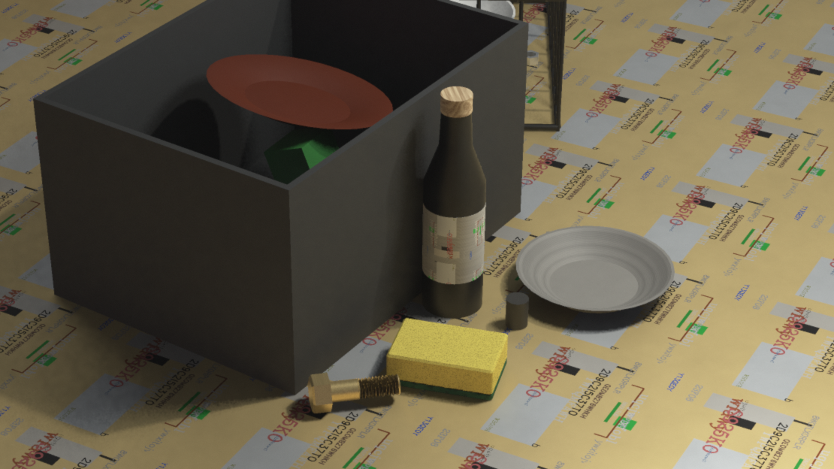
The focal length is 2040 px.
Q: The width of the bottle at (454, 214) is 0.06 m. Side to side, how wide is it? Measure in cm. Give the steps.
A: Physical span = 6.0 cm, as given
Answer: 6.0 cm
